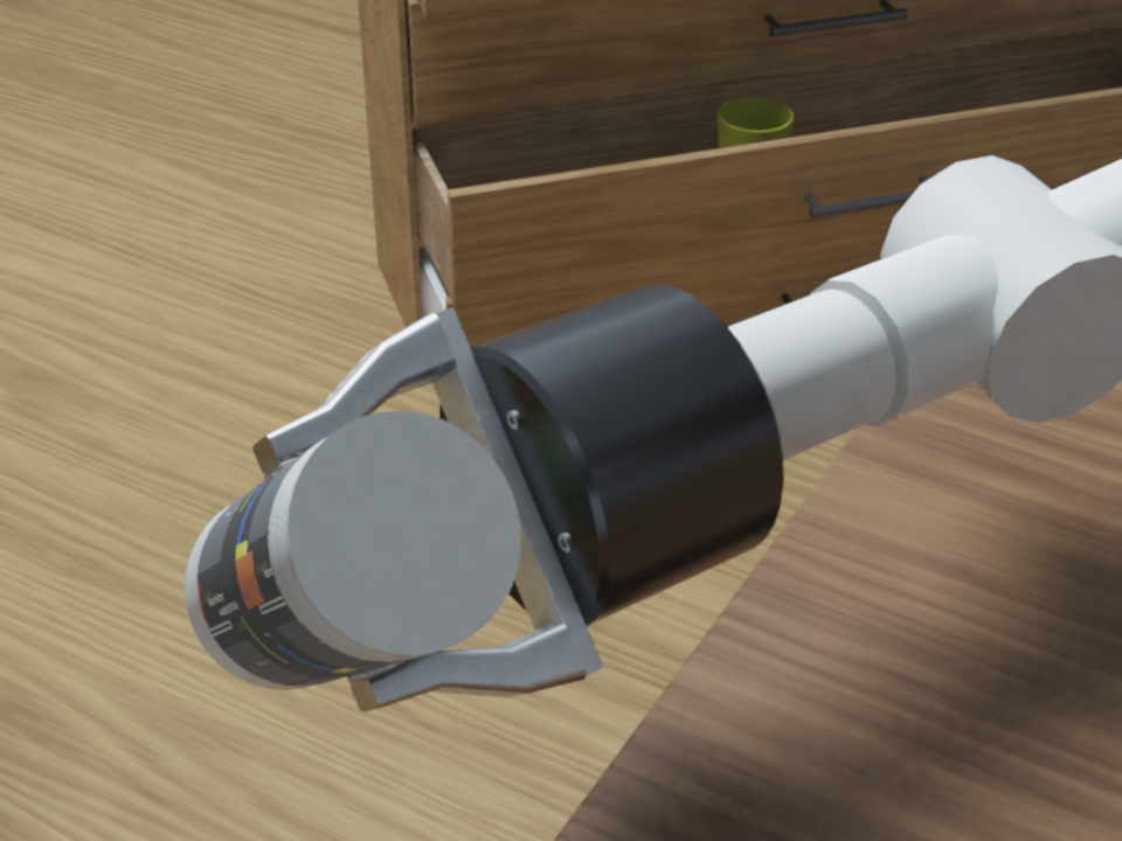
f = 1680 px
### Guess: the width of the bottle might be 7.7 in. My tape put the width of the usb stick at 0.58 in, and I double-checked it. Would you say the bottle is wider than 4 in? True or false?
false

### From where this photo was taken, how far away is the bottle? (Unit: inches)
Its depth is about 13.9 in.

